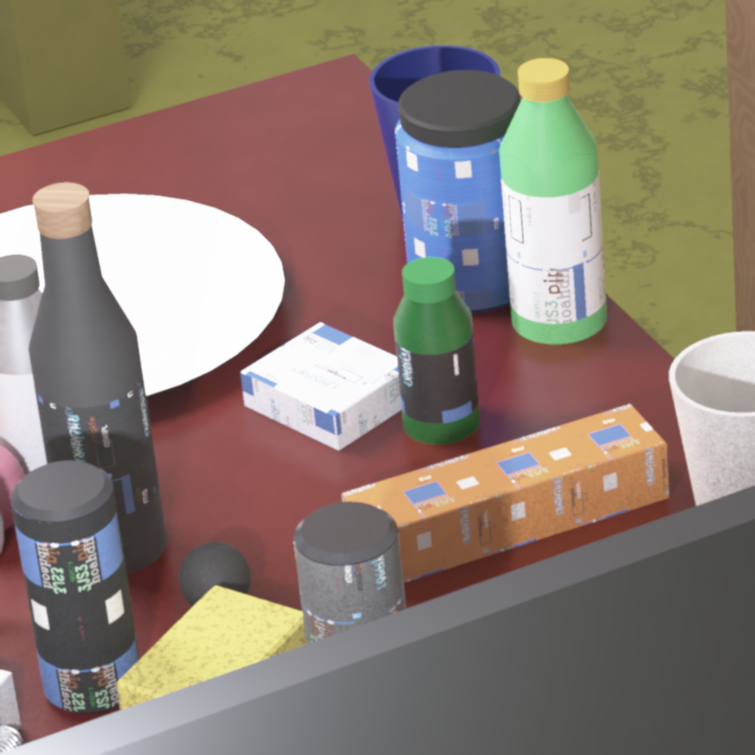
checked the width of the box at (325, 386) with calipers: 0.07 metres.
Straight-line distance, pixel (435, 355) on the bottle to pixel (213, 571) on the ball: 0.17 metres.
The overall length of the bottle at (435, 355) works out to 0.09 metres.
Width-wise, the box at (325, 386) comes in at 0.07 metres.
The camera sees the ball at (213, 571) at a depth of 1.62 metres.
